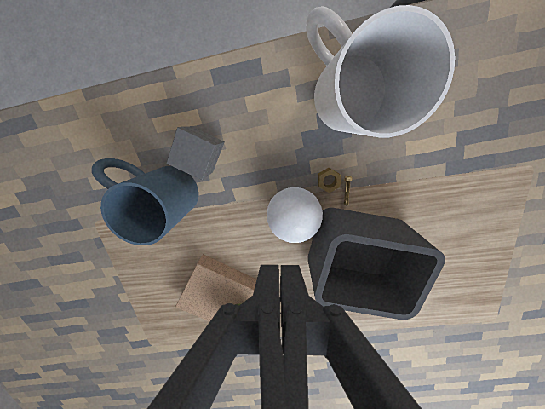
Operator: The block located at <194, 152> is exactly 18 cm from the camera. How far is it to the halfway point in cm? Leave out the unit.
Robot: 9
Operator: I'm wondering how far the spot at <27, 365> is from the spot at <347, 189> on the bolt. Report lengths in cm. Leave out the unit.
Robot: 52
